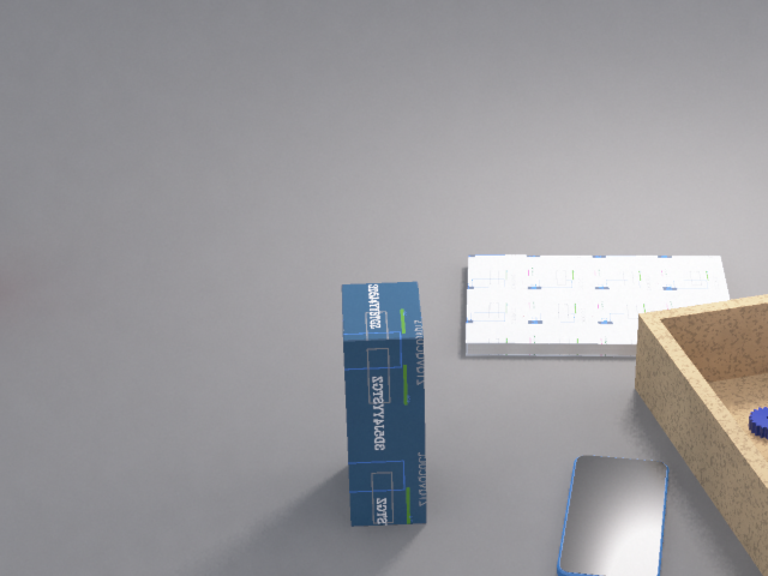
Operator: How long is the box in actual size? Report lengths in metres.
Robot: The true length of the box, not its pixel size, is 0.19 meters.
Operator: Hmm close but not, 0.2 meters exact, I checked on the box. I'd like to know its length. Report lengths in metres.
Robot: The overall length of the box works out to 0.2 meters.
